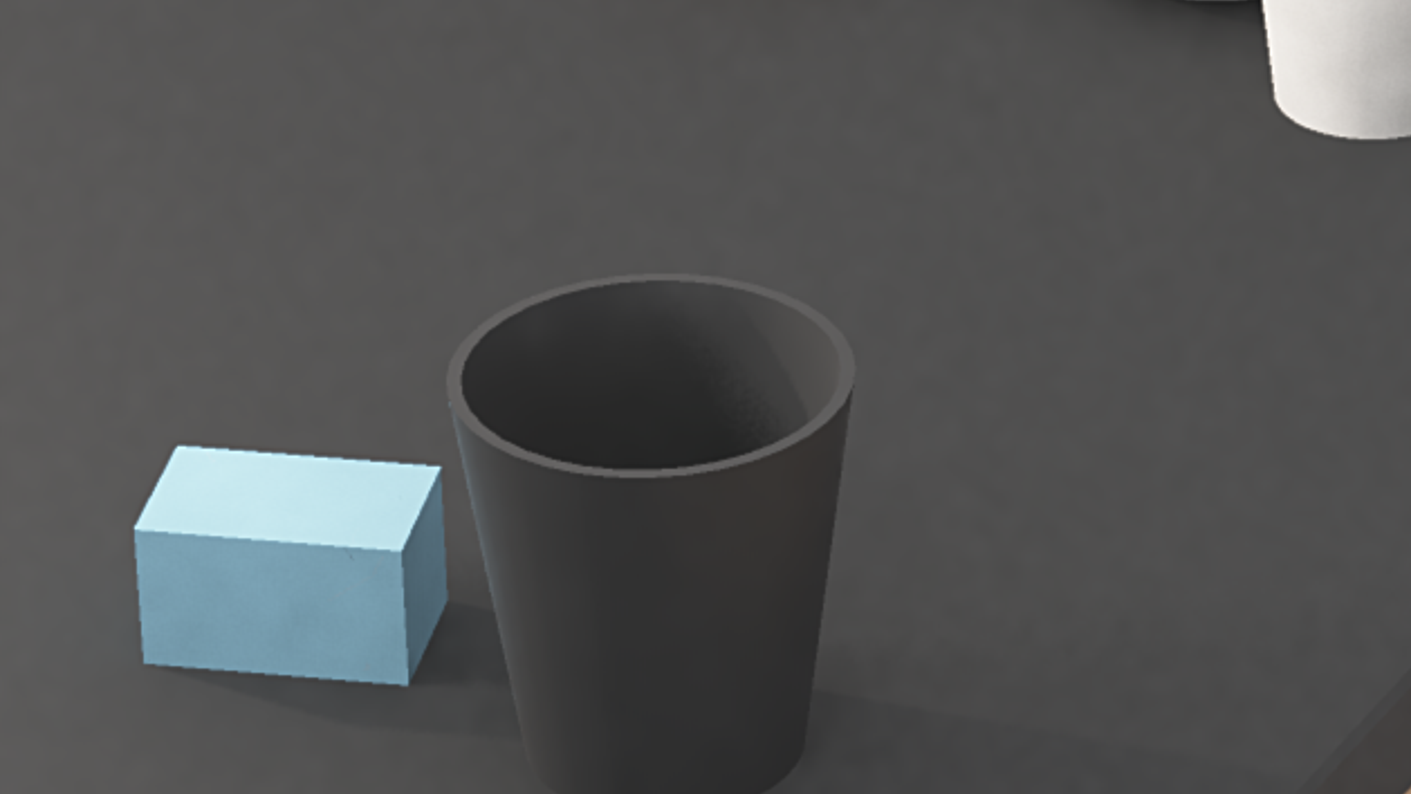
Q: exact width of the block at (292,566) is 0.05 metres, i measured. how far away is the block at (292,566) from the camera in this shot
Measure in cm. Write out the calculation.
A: Actual size ≈ 5.0 cm (your figure)
Opposite edges: (138, 553), (444, 577)
Apparent size = √((444 - 138)² + (577 - 553)²) = 307 px
Focal length ≈ 8850 px
Depth = focal length × actual size / apparent size = 8850 × 5.0 / 307 = 144.1 cm
